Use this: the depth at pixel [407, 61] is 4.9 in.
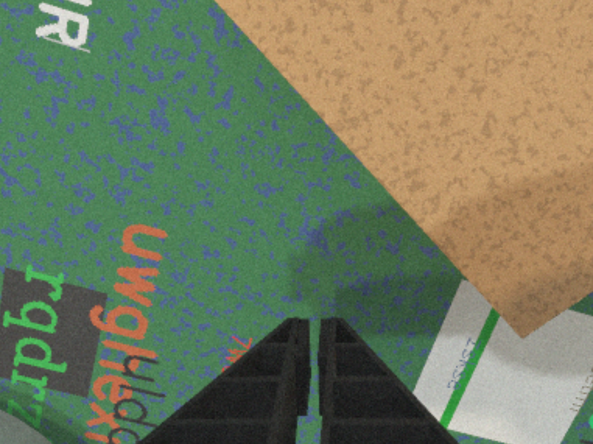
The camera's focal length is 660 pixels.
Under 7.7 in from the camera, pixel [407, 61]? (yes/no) yes
